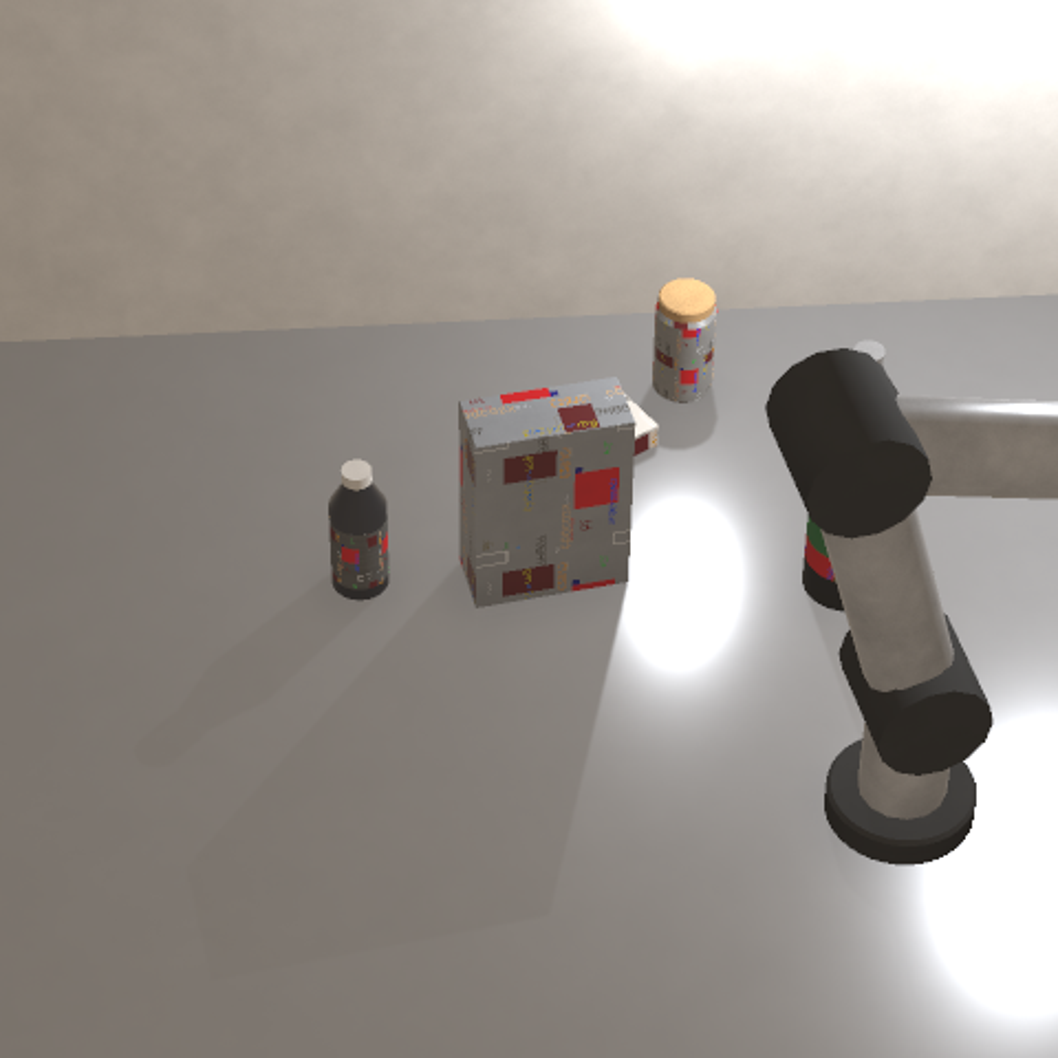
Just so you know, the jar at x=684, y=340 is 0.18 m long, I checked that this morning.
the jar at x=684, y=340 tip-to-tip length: 0.18 m.
